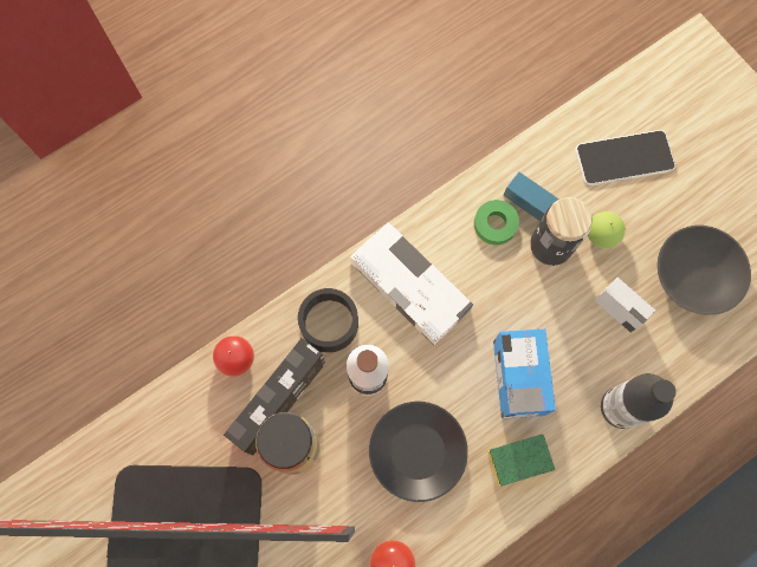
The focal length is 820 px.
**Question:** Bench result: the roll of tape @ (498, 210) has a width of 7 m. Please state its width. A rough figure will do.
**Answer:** That 7 m doesn't fit this picture. I'd estimate 7 centimeters.

